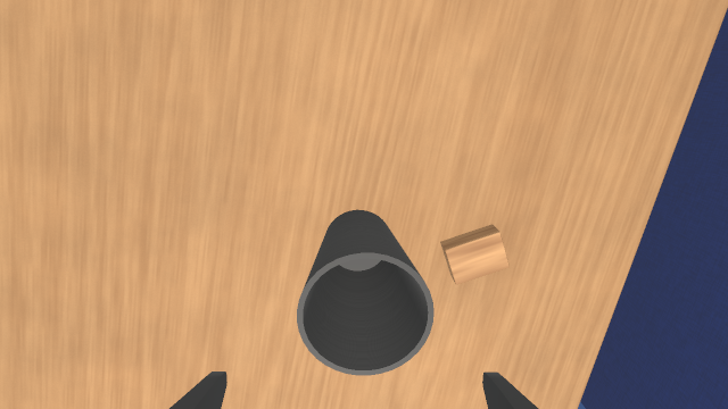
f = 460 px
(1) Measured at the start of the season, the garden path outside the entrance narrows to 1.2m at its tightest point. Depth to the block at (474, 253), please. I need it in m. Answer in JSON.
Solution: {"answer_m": 0.321}
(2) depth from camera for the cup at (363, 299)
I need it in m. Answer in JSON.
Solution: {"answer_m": 0.3}
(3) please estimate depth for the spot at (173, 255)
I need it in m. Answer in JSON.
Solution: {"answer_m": 0.328}
